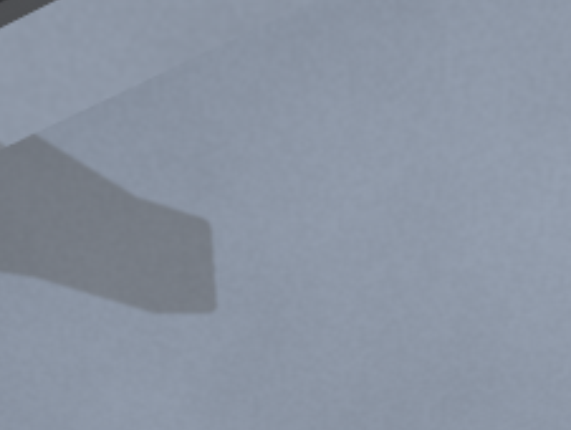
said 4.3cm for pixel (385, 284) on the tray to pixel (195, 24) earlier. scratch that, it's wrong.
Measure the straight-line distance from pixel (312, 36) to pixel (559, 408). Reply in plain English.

The straight-line distance between pixel (312, 36) and pixel (559, 408) is 4.5cm.

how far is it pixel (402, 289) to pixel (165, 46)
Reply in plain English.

As the crow flies, pixel (402, 289) to pixel (165, 46) is 4cm.

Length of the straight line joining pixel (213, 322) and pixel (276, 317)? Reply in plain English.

Pixel (213, 322) and pixel (276, 317) are 0.6cm apart.

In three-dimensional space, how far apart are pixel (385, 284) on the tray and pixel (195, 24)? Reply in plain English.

Measured in 3D, the distance from pixel (385, 284) on the tray to pixel (195, 24) is 3.9cm.

